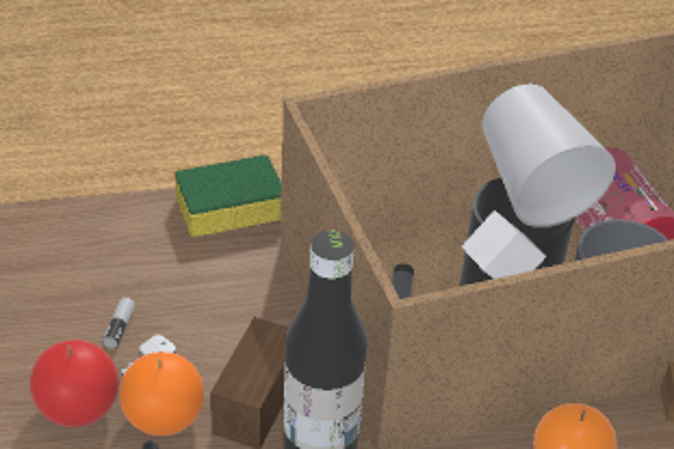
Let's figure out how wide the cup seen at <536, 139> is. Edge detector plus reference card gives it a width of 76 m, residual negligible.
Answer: I think there's been a mix-up: it looks like 76mm, not 76 m.
